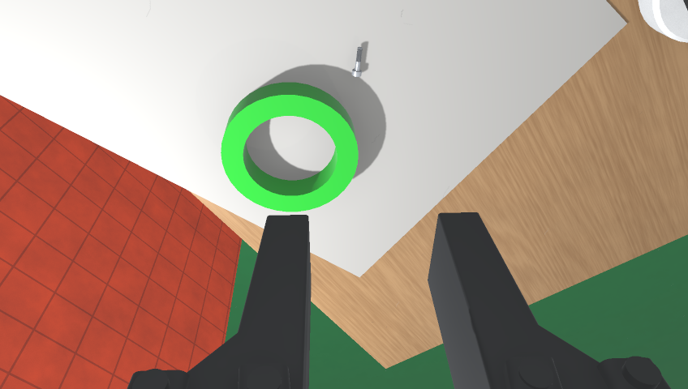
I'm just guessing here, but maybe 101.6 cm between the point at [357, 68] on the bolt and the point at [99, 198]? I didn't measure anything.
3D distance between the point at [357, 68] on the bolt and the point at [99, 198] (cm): 59.1
